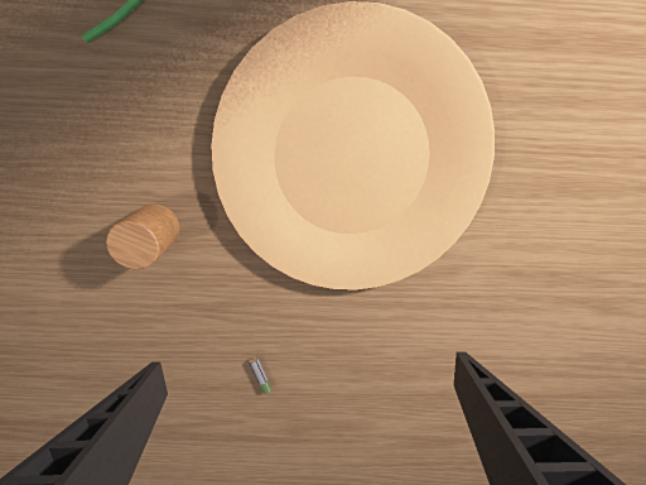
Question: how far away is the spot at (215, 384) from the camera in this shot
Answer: The camera is 44.3 centimeters from the spot at (215, 384).

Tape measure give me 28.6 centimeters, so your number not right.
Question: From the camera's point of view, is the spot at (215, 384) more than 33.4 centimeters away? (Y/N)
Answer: N.

